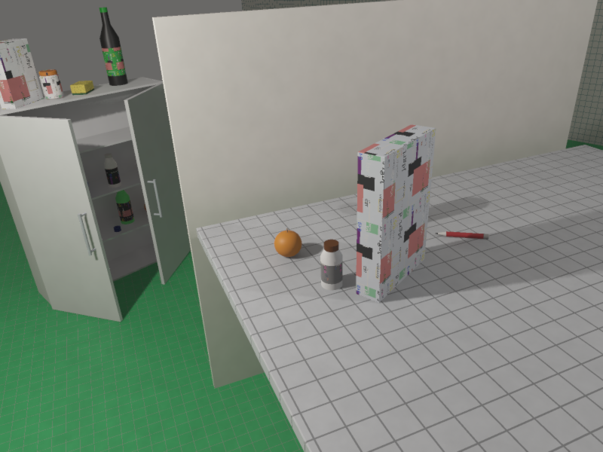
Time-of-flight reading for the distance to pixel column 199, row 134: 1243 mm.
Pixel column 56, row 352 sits 1798 mm from the camera.
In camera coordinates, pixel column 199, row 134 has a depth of 1243 mm.
